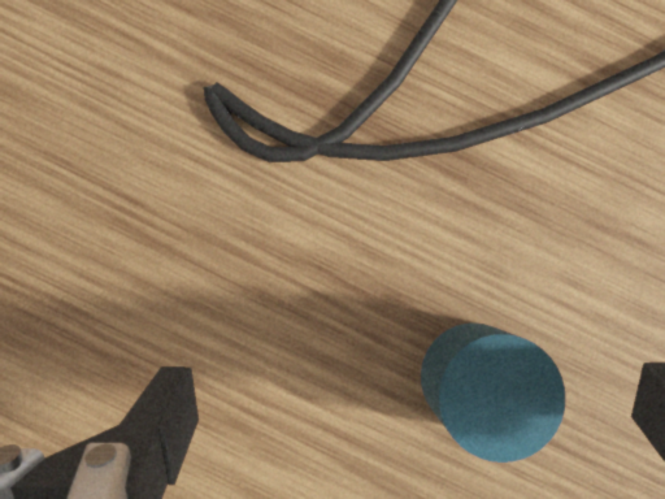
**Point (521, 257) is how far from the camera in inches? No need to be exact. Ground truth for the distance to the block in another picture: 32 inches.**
5 inches.

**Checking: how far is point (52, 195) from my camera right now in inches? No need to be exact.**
5 inches.

